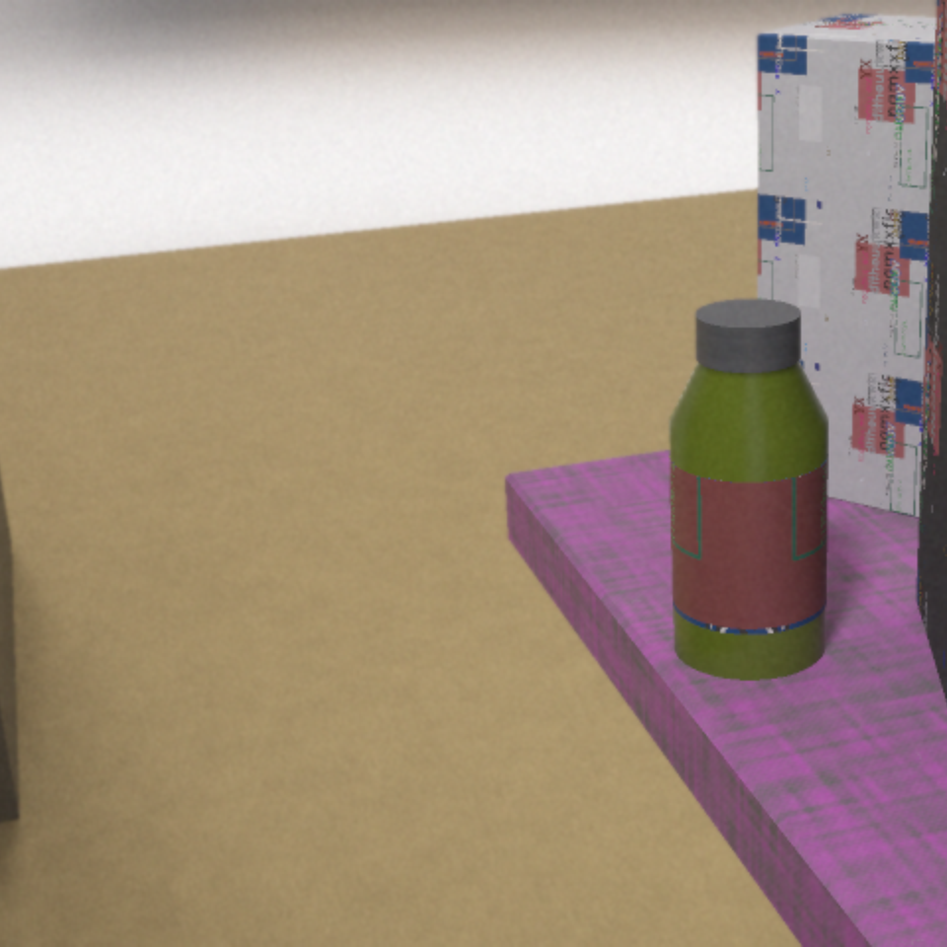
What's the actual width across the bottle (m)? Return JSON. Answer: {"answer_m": 0.045}
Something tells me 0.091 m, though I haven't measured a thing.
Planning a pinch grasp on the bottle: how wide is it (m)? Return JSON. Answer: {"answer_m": 0.045}
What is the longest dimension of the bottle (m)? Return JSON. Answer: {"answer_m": 0.111}
